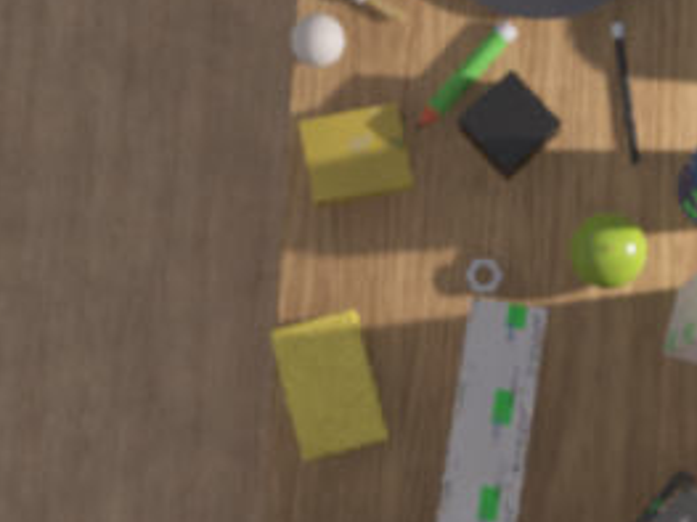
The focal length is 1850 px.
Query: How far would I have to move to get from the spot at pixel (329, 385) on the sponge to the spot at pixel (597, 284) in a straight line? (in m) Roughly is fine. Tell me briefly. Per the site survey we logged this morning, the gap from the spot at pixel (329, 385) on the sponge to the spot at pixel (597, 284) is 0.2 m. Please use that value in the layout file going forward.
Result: 0.2 m, as you mentioned.
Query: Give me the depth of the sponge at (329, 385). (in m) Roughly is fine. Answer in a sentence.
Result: It's 1.3 m away.
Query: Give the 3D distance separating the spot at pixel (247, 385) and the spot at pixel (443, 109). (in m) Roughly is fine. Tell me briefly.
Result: 0.8 m
